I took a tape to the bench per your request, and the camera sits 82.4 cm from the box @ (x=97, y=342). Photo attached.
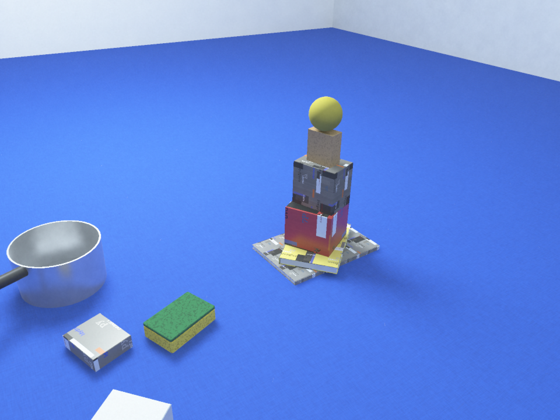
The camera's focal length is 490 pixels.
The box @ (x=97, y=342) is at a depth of 82.4 cm.
